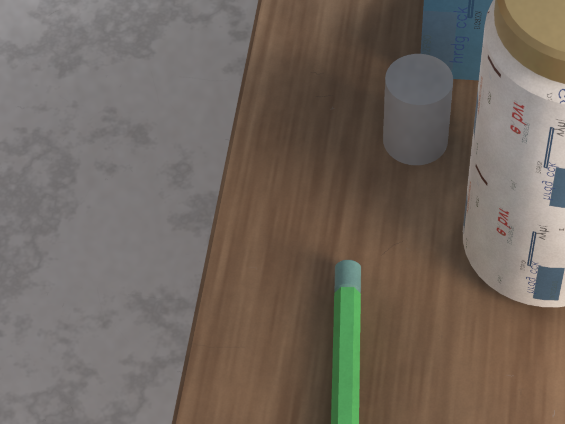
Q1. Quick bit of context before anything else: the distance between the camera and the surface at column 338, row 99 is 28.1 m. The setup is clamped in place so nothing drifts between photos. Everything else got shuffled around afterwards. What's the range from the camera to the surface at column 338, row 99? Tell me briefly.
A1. Roughly 28.1 inches. The 28.1 m figure must have the wrong number or unit.

